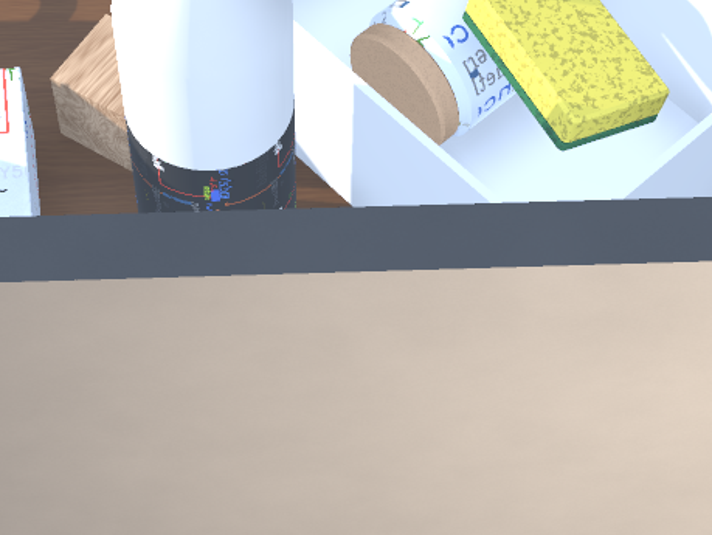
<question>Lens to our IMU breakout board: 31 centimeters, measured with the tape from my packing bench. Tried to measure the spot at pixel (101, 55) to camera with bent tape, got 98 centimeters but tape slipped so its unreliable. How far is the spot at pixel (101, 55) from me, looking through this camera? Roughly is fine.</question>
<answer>120 centimeters</answer>
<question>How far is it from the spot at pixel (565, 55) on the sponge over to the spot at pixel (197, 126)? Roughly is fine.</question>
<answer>23 centimeters</answer>
